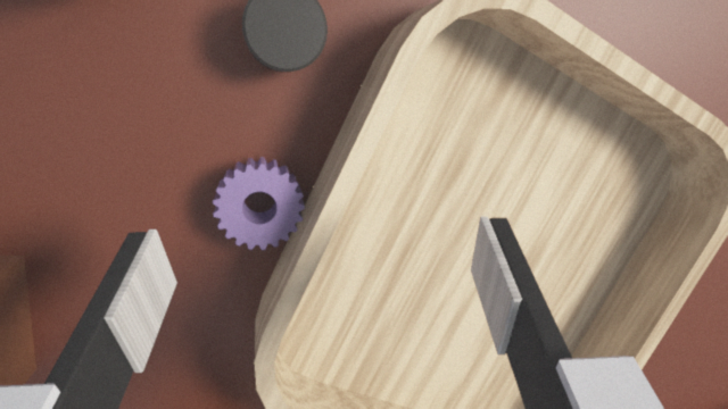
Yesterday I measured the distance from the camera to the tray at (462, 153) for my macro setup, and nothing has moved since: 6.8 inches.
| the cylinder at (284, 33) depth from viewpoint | 5.2 inches. |
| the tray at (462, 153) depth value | 6.8 inches. |
